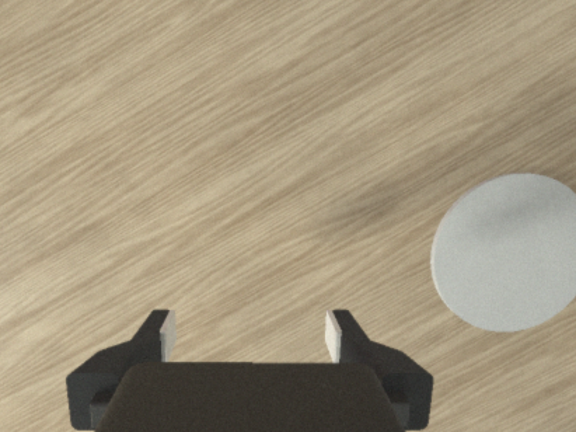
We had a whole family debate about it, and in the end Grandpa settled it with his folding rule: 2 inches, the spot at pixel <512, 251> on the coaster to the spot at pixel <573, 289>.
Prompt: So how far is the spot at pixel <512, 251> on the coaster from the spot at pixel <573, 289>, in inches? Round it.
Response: 2 inches

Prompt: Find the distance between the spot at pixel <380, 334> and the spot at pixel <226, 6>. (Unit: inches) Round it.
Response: 9 inches

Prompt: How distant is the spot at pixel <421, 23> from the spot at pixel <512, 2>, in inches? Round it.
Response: 2 inches

